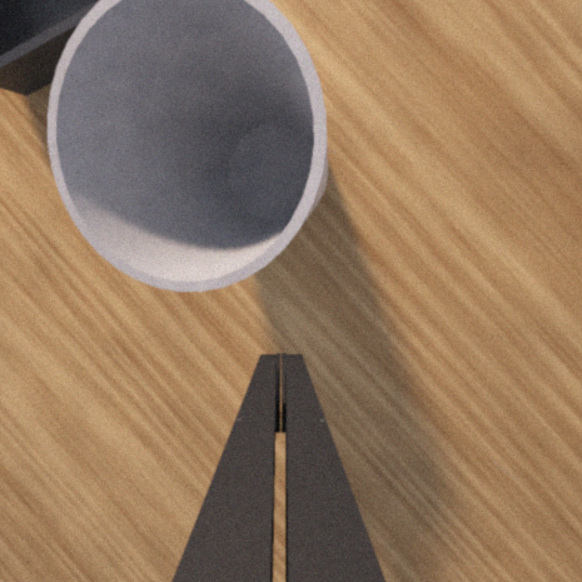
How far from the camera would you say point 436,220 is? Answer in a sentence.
The camera is separated from point 436,220 by 18.1cm.
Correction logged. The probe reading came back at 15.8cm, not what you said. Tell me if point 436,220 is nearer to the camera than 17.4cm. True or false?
true
